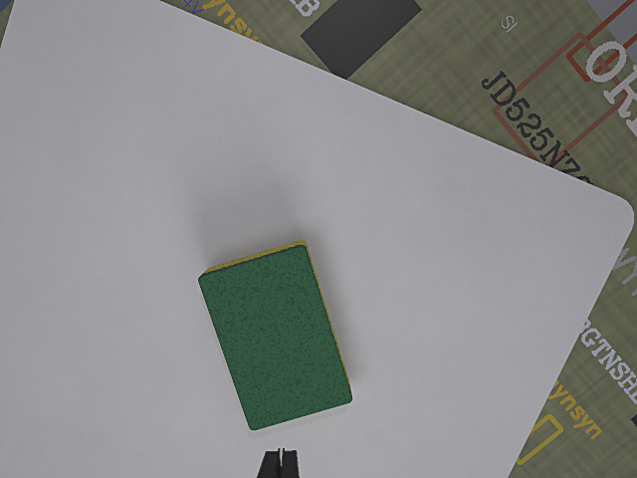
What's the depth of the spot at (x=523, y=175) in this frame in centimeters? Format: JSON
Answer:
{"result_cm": 31.4}
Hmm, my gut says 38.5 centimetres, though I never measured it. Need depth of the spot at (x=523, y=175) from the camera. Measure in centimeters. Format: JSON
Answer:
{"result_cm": 31.4}
